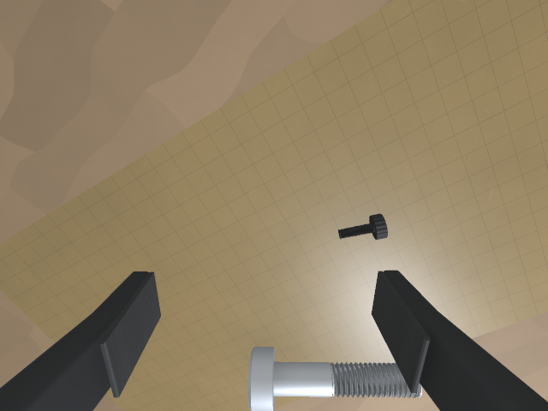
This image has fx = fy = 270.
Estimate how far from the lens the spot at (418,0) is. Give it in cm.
12.7 centimetres
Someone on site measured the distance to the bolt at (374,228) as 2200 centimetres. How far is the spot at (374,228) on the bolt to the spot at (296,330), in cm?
9.4 centimetres
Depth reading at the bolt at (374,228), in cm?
2200 centimetres can't be right. It looks like about 15.3 centimetres.
